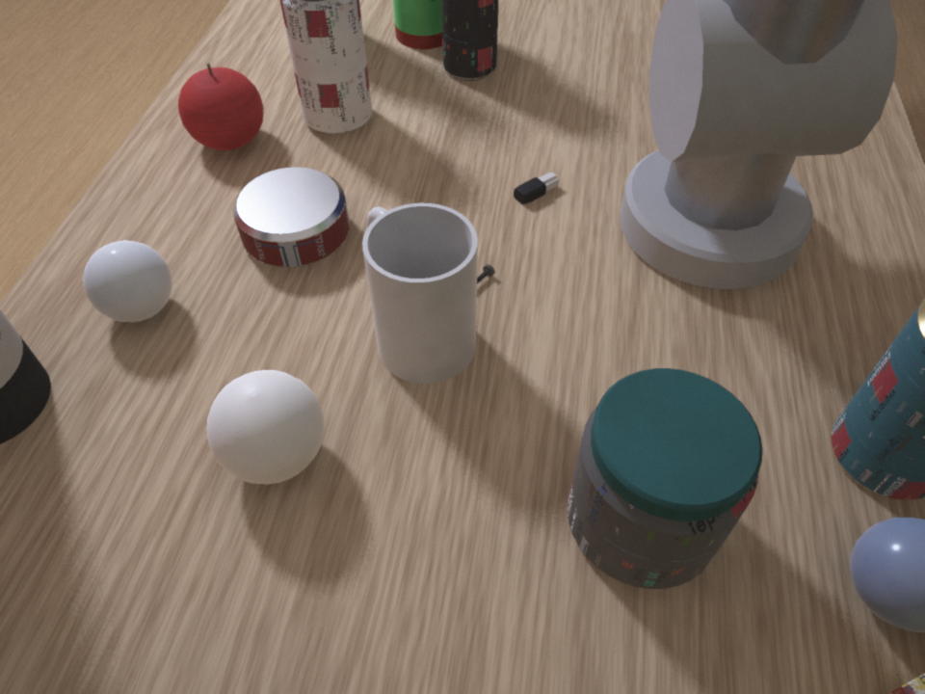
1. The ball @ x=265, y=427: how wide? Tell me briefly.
I'd say 6.4 cm.
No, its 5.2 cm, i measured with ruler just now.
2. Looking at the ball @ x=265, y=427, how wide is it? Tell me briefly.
5.2 cm
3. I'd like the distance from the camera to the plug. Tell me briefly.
48.8 cm from the camera.
